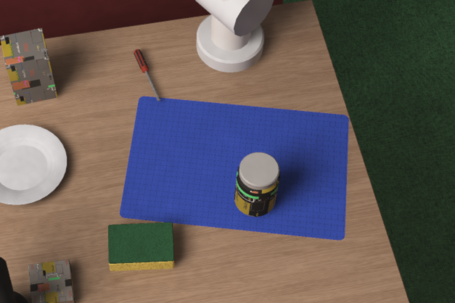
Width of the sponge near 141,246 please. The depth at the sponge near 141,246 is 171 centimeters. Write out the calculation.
Distance from the camera ≈ 171.0 cm, as given
Endpoints: (108, 247), (173, 245)
Size in pixels = √((173 − 108)² + (247 − 245)²) = 65 px
Focal length ≈ 860 px
Physical size = distance from the camera × size in pixels ÷ focal length = 171.0 × 65 ÷ 860 = 12.9 cm
